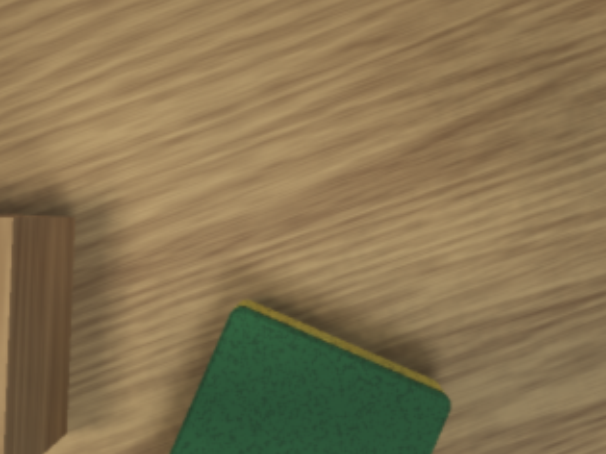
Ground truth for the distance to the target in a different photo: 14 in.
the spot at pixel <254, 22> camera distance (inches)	10.8
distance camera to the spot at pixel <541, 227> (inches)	10.8
